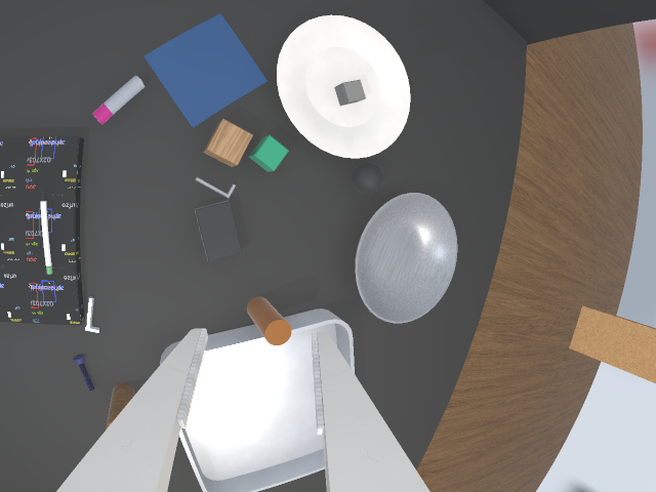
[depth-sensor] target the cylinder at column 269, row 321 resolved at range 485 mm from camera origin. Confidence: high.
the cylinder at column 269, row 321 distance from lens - 485 mm
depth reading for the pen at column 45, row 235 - 380 mm
